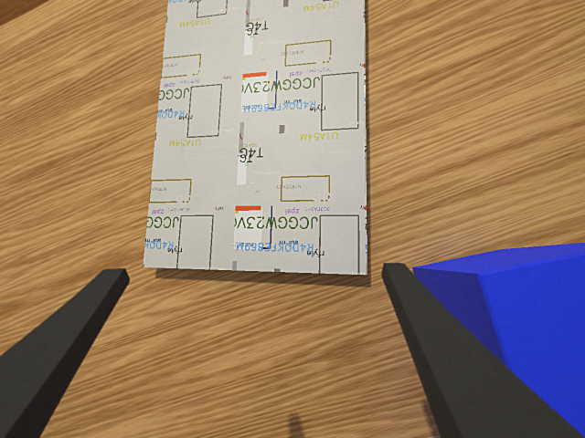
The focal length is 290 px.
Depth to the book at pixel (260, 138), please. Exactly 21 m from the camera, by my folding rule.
Roughly 21 cm. The 21 m figure must have the wrong number or unit.
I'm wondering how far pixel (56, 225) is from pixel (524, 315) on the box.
31.1 cm
